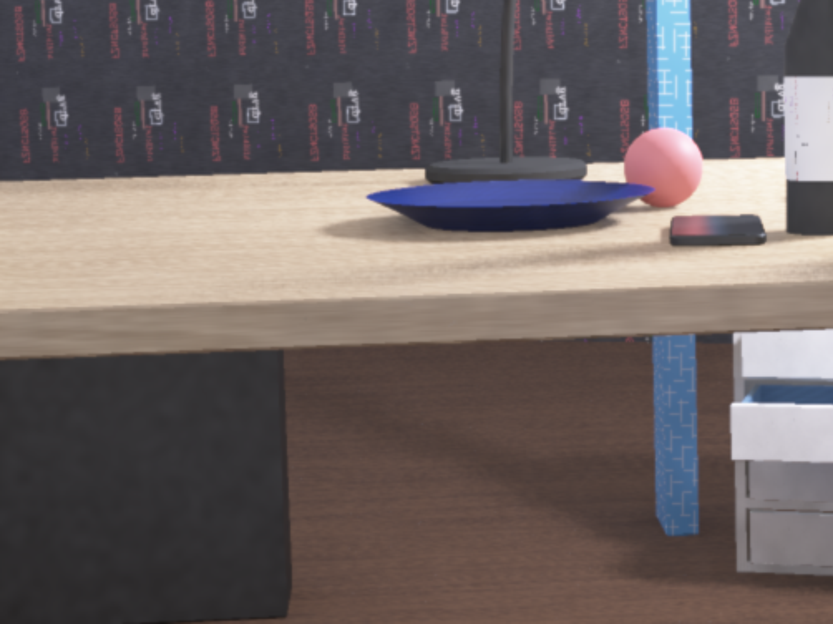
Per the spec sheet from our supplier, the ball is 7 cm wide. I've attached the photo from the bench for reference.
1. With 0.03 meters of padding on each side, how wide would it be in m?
0.13 meters
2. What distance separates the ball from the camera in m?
1.81 meters
